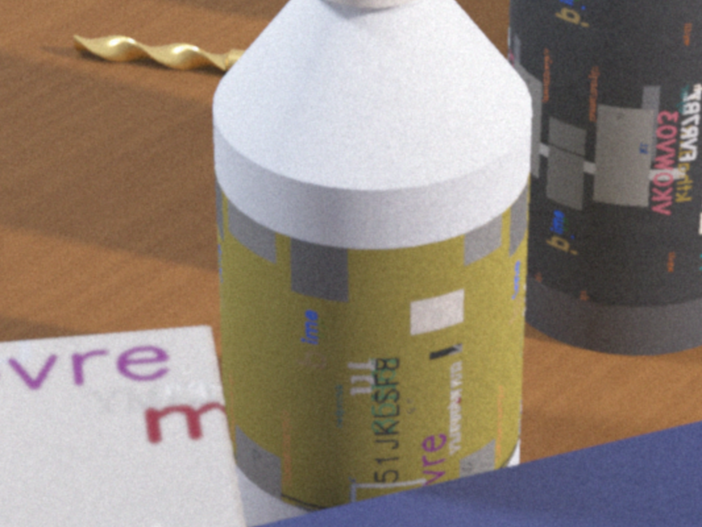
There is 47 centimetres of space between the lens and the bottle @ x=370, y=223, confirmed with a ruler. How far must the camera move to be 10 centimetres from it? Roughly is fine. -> 37 centimetres
